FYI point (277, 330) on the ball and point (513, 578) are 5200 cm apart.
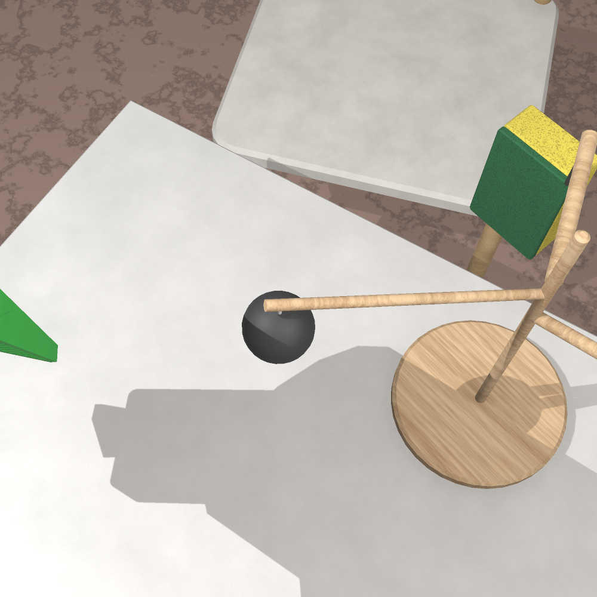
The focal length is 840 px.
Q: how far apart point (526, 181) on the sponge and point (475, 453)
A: My estimate is 21.3 cm.
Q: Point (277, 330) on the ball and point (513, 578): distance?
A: That 5200 cm doesn't fit this picture. I'd estimate 30.3 cm.
